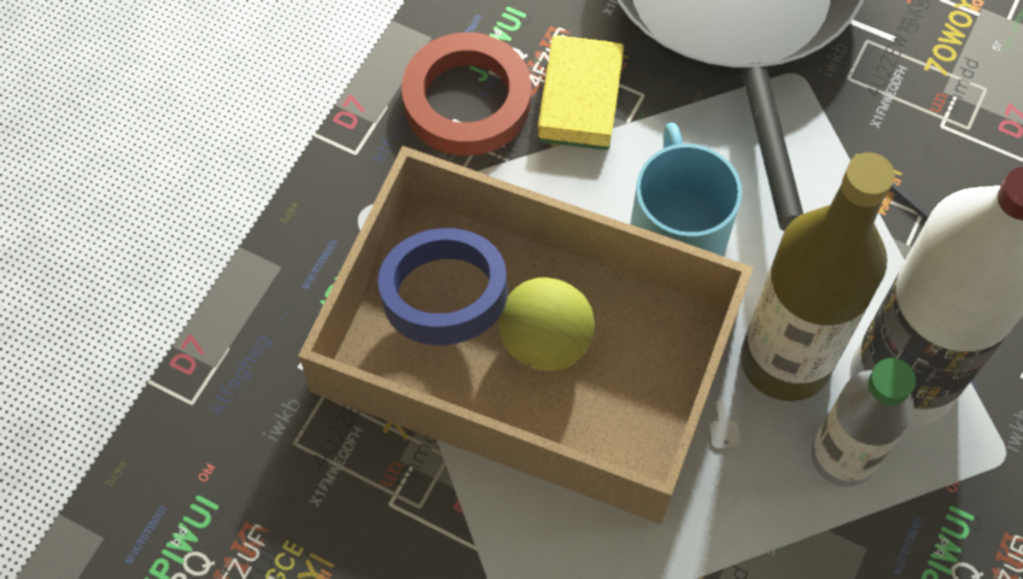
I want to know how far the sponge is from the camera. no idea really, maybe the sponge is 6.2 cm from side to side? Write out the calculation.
Physical span ≈ 6.3 cm
Opposite edges: (544, 88), (616, 97)
Span in the image = sqrt((616 - 544)^2 + (97 - 88)^2) = 73 px
Focal length ≈ 1440 px
Depth = focal length * physical span / span in the image = 1440 * 6.3 / 73 = 124.3 cm
